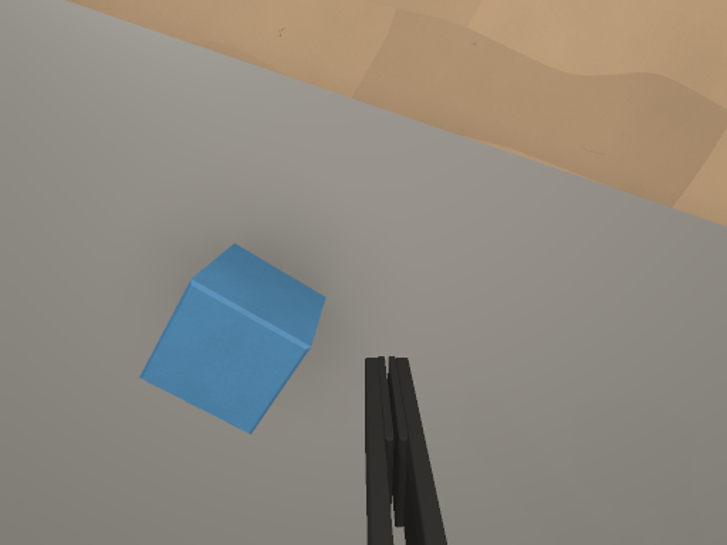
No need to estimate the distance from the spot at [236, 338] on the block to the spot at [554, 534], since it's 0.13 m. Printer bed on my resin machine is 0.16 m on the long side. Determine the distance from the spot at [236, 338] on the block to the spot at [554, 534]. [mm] 130
